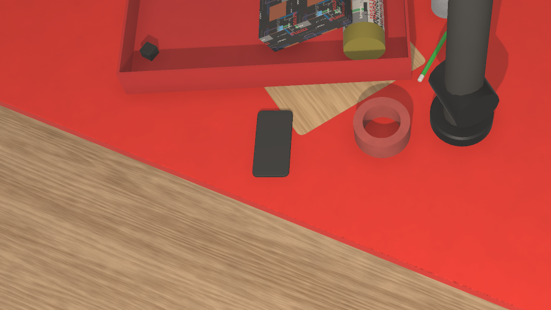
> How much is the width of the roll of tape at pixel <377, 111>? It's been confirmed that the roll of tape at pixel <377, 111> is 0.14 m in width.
0.14 m.
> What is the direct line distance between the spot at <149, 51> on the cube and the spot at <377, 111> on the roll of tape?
0.64 m.
